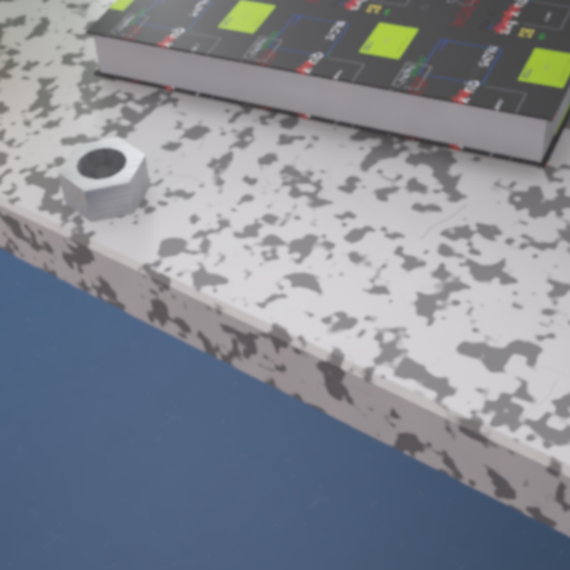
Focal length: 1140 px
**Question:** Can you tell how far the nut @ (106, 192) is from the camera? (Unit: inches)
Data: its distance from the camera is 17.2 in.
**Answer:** 17.2 in.

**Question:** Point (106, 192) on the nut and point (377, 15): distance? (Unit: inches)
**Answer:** 5.7 in.

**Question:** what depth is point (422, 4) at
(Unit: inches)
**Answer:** 19.6 in.

